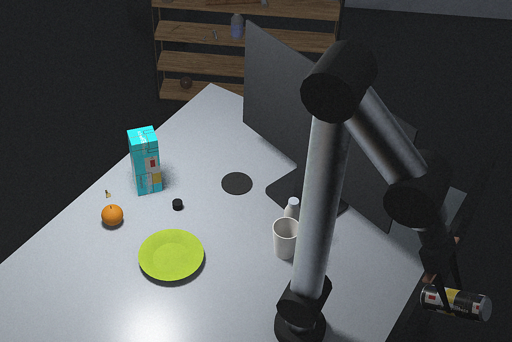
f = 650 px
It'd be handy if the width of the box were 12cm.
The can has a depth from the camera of 128cm.
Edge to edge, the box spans 8cm.
